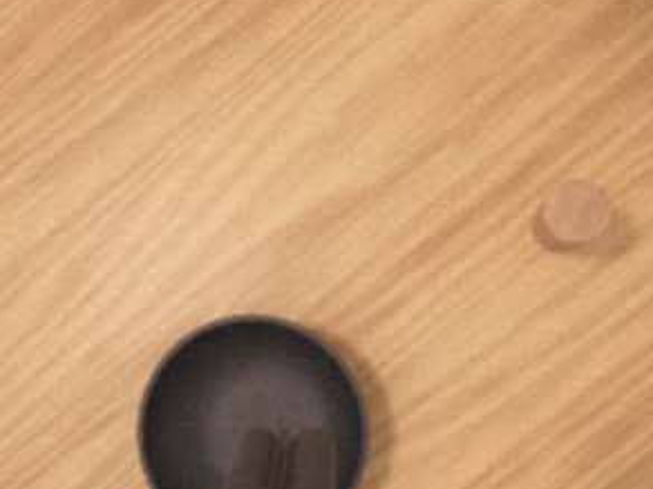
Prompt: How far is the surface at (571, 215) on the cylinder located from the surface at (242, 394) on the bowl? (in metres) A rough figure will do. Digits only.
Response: 0.18

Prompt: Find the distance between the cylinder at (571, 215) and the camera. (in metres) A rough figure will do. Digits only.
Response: 0.35

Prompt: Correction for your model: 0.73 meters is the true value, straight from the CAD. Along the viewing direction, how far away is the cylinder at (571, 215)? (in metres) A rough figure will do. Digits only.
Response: 0.73

